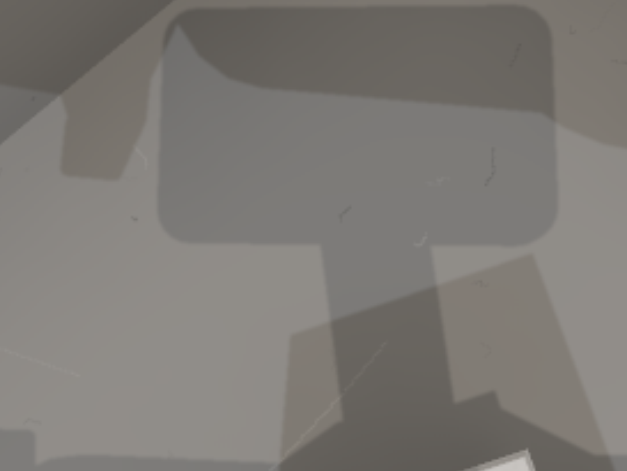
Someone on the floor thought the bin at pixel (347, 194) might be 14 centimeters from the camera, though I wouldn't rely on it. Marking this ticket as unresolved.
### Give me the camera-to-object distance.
19 centimeters

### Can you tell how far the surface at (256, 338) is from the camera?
19 centimeters

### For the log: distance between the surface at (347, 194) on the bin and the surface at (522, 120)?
3 centimeters

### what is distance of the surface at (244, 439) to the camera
19 centimeters

